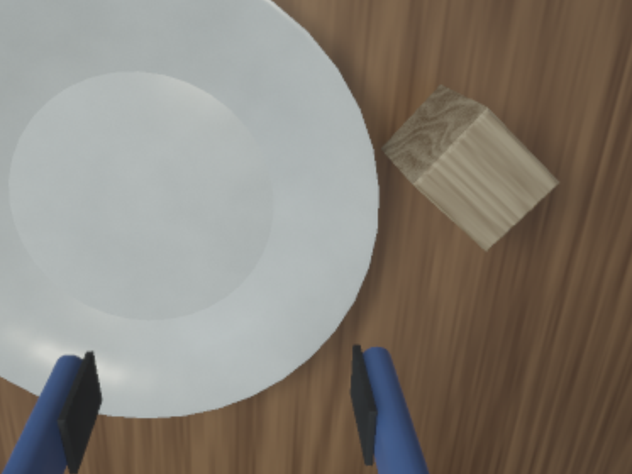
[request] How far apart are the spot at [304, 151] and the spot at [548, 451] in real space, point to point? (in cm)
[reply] 24.1 cm
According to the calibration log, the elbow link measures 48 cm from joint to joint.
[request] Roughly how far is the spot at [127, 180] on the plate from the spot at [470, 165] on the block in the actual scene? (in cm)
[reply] 14.7 cm
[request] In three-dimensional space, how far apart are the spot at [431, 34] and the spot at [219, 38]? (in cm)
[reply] 9.1 cm
